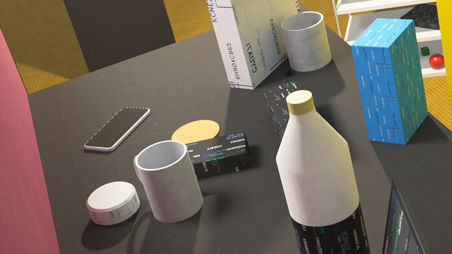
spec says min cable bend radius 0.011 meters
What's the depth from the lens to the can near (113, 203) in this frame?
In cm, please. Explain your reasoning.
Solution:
Physical span ≈ 8.3 cm
Edges: (89, 213), (136, 194)
Span in pixels = √((136 - 89)² + (213 - 194)²) = 51 px
Focal length ≈ 880 px
Distance = focal length × physical span / span in pixels = 880 × 8.3 / 51 = 143.2 cm
